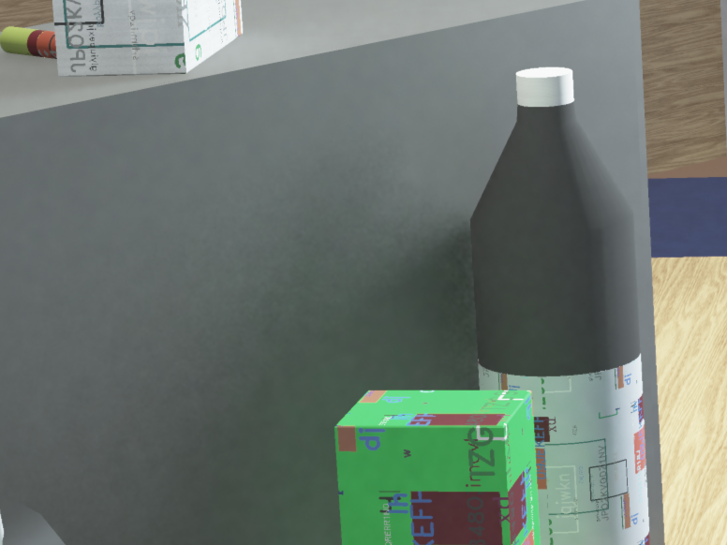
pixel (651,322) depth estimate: 7.2 feet
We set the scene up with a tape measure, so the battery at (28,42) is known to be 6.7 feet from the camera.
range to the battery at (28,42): 6.7 feet
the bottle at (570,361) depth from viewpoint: 6.7 feet
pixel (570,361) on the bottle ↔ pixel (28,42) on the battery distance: 1.1 feet
